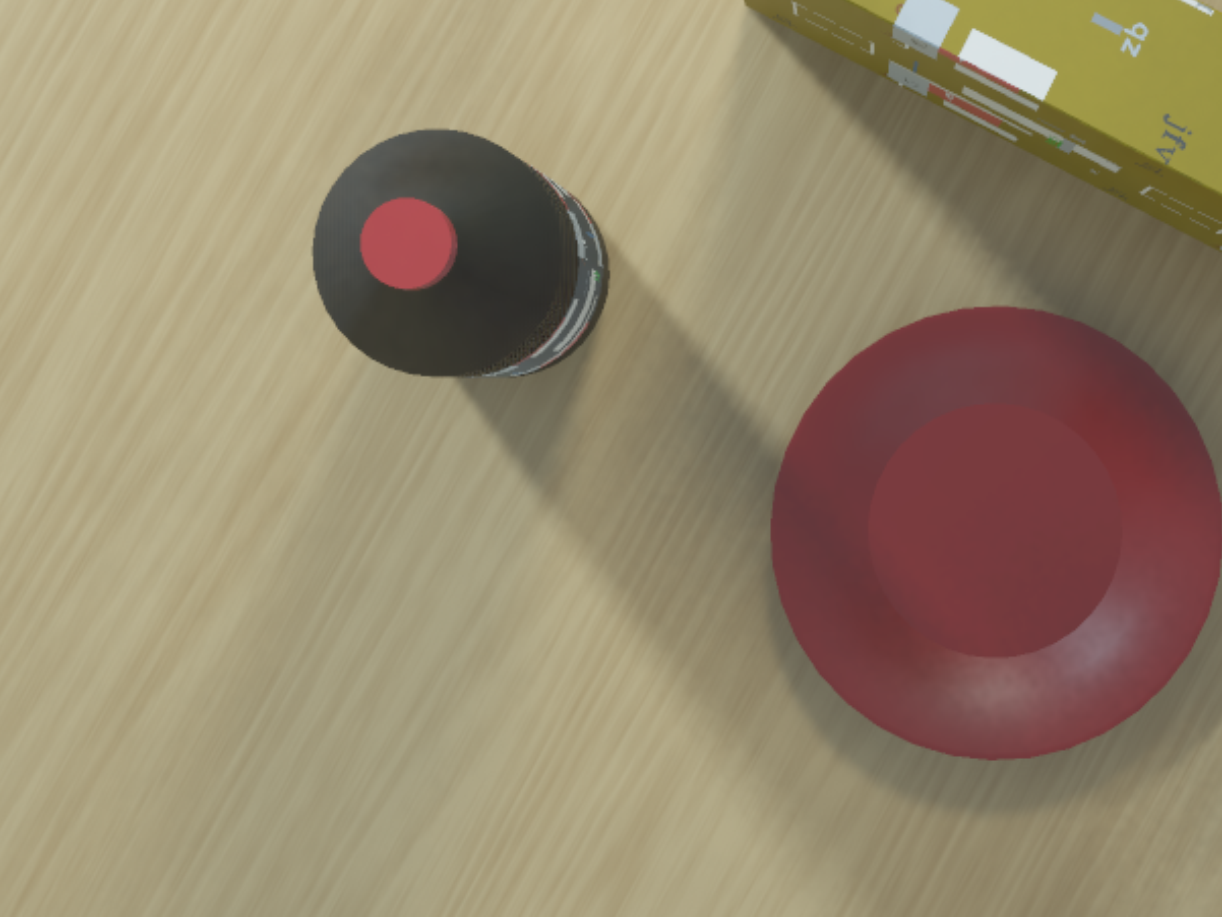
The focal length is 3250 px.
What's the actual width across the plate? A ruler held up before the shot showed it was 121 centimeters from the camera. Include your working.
Depth ~ 121.0 cm, as given
Endpoints: (795, 432), (1198, 633)
Size in the image = sqrt((1198 - 795)**2 + (633 - 432)**2) = 450 px
Physical size = depth * size in the image / focal length = 121.0 * 450 / 3250 = 16.8 cm
